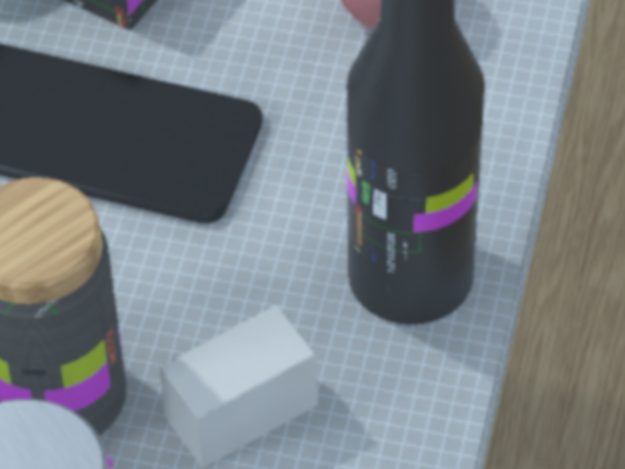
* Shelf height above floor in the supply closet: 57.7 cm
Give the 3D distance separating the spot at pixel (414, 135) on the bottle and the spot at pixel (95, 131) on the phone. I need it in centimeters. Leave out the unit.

23

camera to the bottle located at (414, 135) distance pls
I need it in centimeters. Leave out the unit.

111.5

